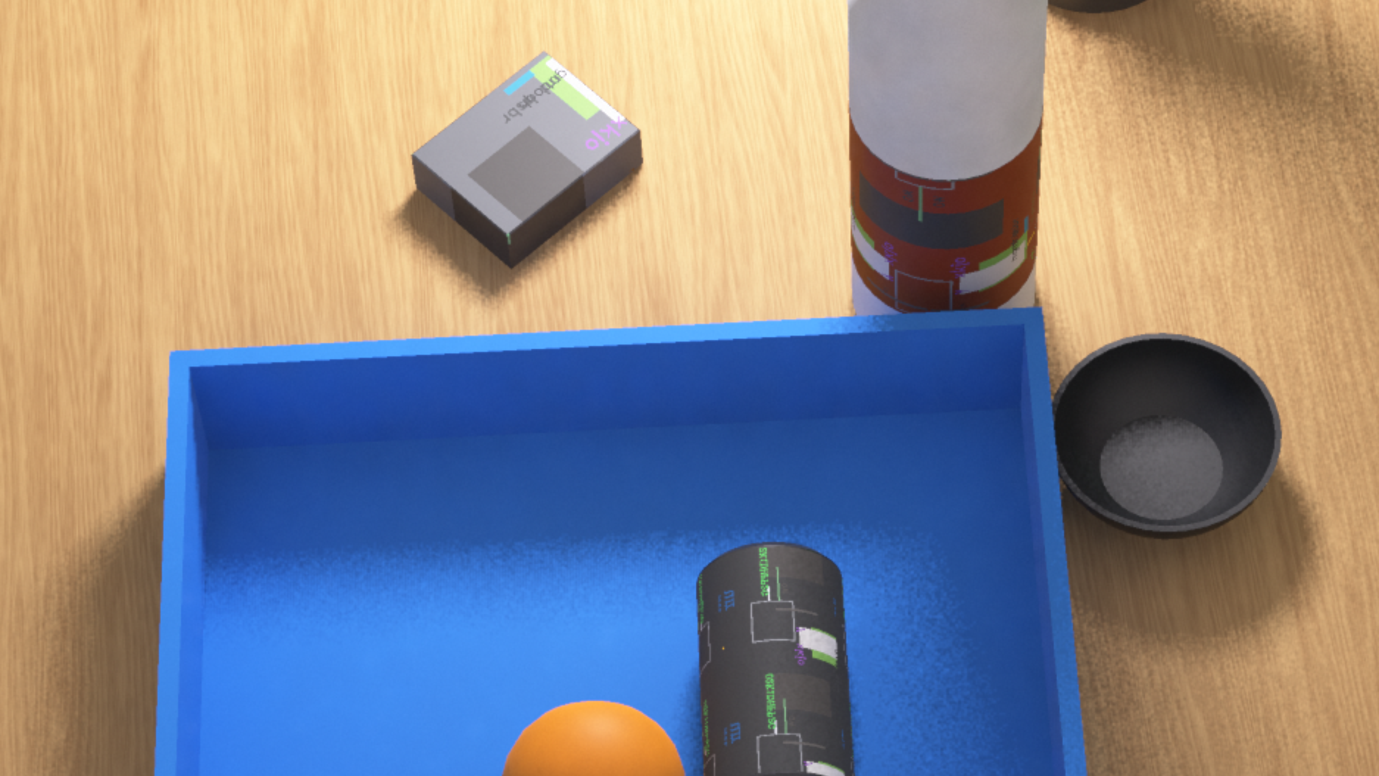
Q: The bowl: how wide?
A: 0.1m
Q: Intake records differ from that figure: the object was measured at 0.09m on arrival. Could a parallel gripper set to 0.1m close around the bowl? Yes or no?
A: Yes
